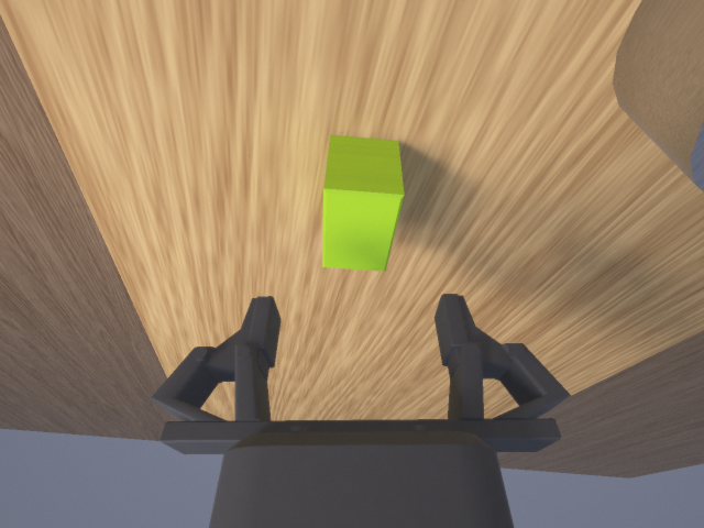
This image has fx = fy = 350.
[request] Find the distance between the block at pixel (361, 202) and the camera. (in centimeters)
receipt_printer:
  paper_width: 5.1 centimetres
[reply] roughly 16 centimetres
